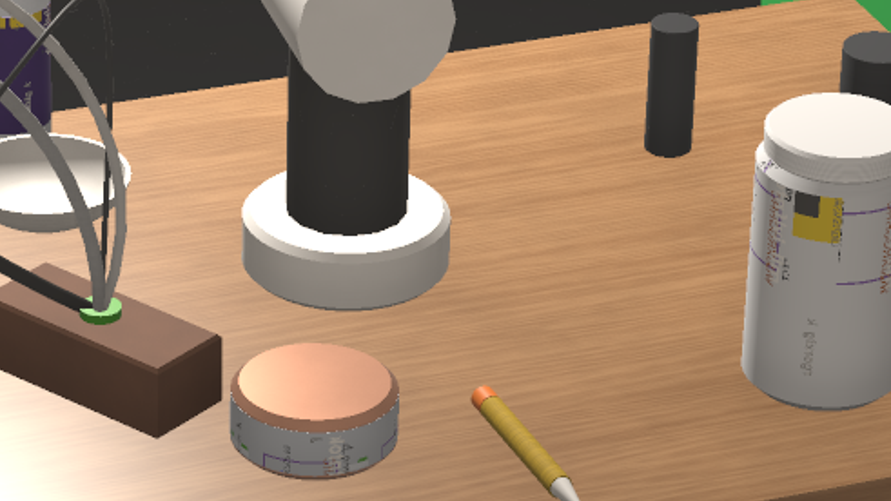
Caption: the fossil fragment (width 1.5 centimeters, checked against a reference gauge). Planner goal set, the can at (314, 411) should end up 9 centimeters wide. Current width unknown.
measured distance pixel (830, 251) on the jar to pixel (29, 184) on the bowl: 49 centimeters
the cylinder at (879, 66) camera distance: 276 centimeters
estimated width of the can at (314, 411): 8 centimeters
